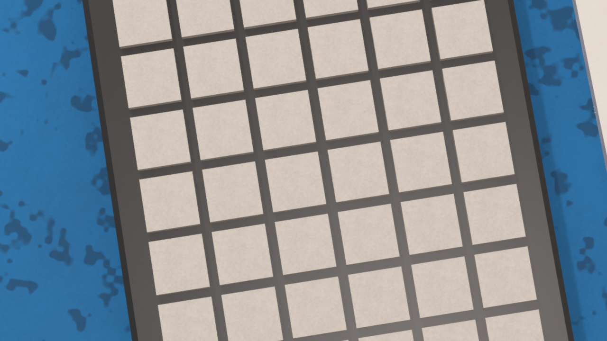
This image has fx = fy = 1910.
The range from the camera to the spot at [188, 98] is 0.58 metres.
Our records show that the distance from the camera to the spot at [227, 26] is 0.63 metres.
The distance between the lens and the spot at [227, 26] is 0.63 metres.
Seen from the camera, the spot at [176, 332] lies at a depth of 0.62 metres.
